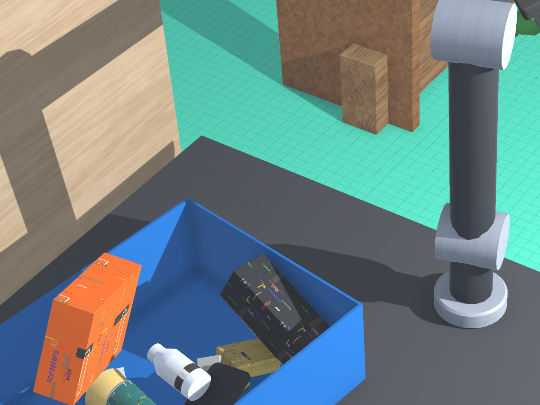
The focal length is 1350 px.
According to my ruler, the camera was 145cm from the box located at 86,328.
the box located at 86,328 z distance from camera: 145cm
